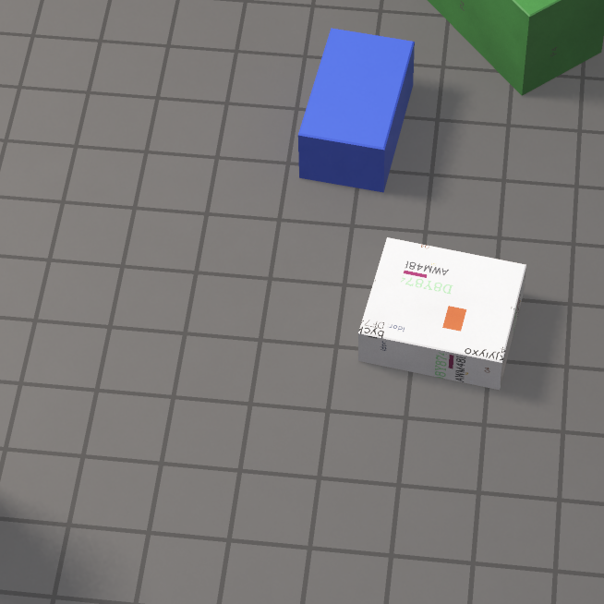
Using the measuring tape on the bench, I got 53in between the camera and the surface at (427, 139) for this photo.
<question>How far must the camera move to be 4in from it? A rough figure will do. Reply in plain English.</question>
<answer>That would be 49in.</answer>
